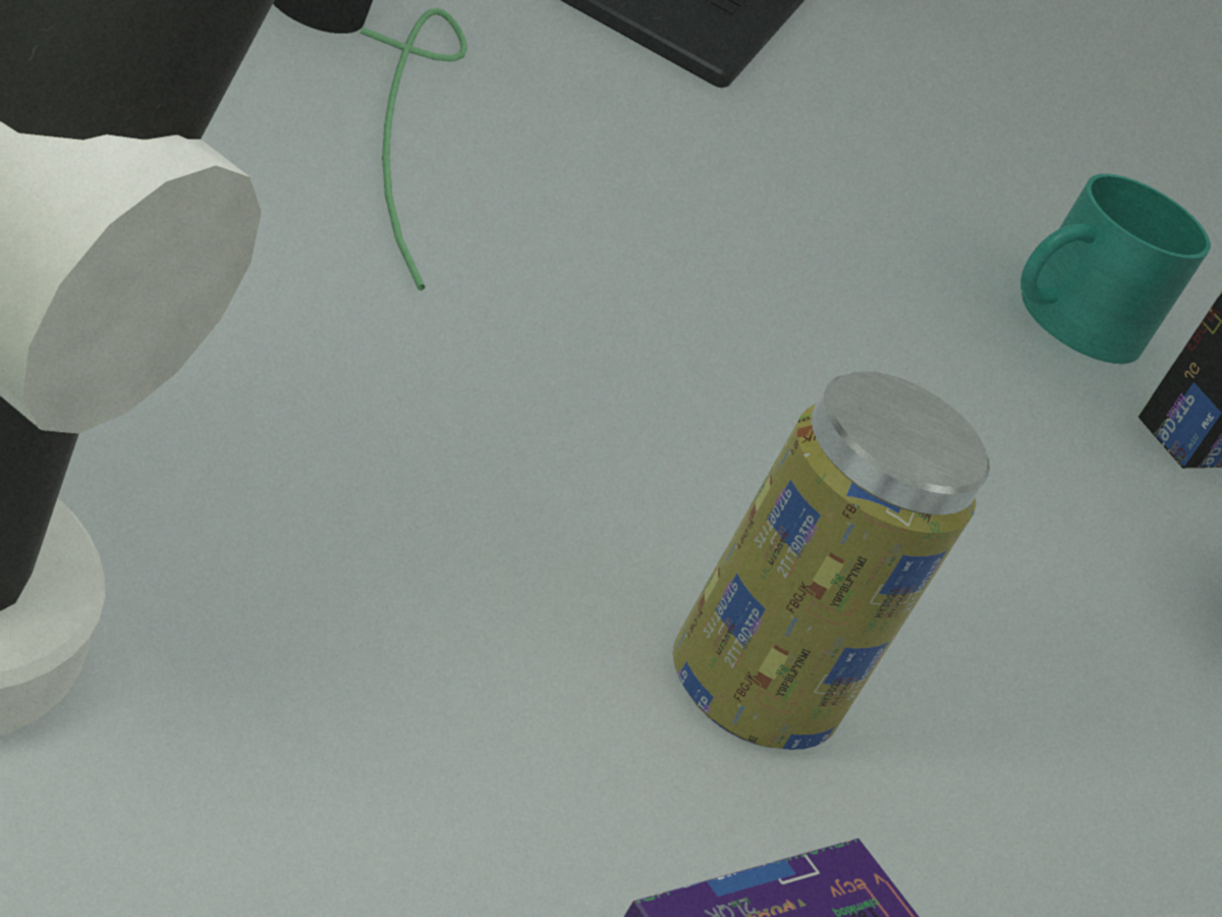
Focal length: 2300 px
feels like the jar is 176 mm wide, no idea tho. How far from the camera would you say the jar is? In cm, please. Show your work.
Actual size: about 7.9 cm
Edge pixels: (747, 510), (910, 613)
Size in the image = sqrt((910 - 747)^2 + (613 - 510)^2) = 193 px
Distance from the camera = focal length * actual size / size in the image = 2300 * 7.9 / 193 = 94.1 cm
